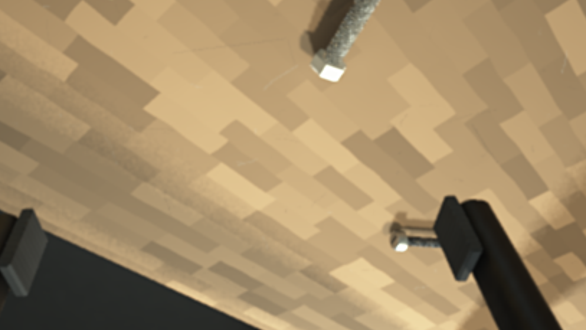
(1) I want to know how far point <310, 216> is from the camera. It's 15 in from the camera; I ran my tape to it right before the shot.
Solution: 15 in
